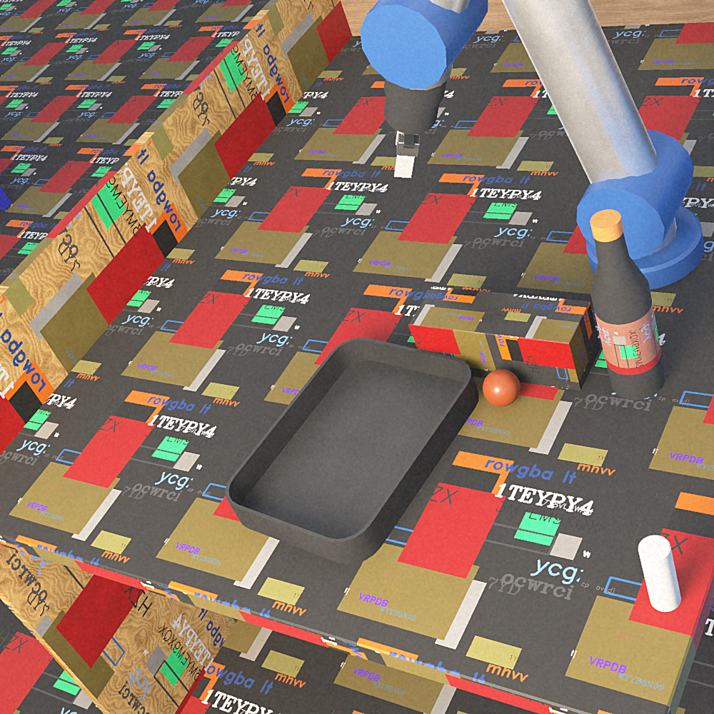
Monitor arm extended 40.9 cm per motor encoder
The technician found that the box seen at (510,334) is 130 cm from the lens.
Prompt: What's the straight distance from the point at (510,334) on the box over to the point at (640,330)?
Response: 16 cm

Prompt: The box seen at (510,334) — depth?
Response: 130 cm

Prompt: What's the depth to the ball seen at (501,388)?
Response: 130.1 cm

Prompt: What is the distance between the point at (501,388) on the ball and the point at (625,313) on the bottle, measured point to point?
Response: 18.3 cm

